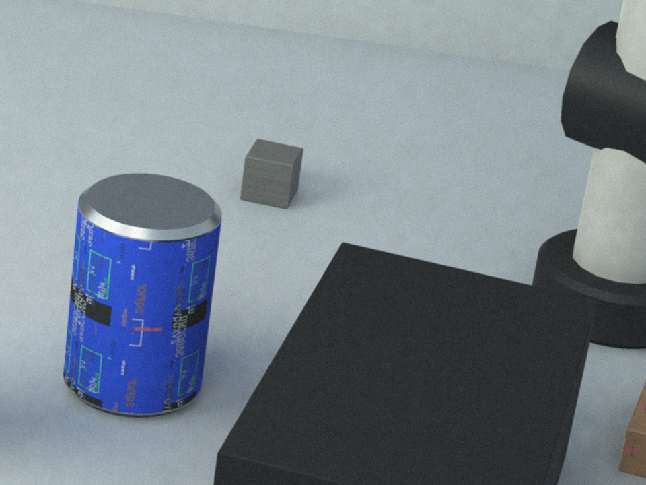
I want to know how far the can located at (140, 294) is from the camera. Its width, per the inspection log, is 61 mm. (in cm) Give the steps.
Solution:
Actual span = 6.1 cm, as given
Endpoints: (71, 288), (211, 302)
Span in the image = √((211 − 71)² + (302 − 288)²) = 141 px
Focal length ≈ 2080 px
Distance from the camera = focal length × actual span / span in the image = 2080 × 6.1 / 141 = 90.0 cm
